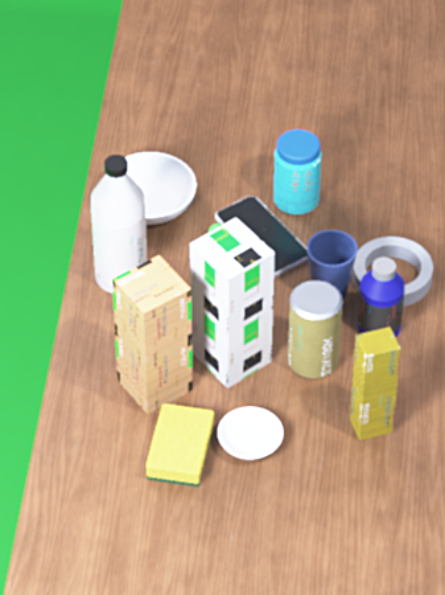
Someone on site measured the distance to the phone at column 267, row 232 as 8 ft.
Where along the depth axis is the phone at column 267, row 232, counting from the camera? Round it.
8 ft from the camera.
